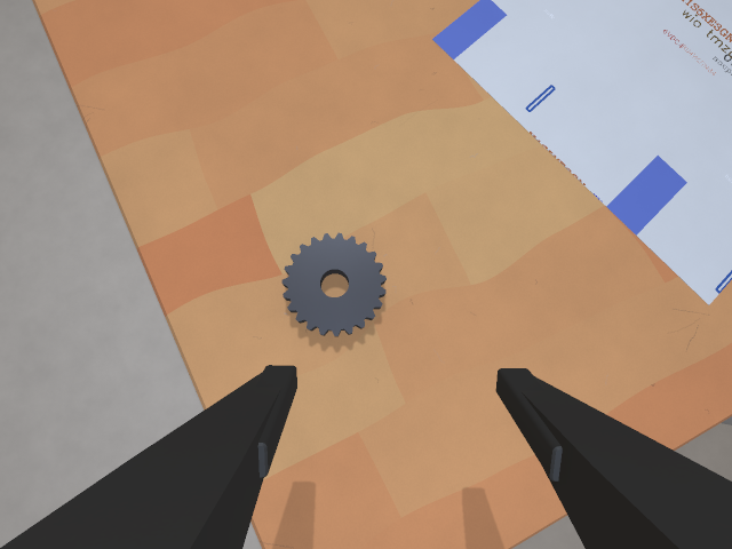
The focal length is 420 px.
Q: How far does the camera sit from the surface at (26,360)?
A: 766 millimetres
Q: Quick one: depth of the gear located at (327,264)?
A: 203 millimetres
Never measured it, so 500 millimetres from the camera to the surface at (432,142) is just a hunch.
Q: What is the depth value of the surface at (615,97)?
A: 242 millimetres
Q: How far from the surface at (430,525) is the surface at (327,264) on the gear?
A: 131 millimetres
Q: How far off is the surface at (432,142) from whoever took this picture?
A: 231 millimetres
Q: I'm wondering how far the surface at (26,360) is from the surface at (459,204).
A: 882 millimetres
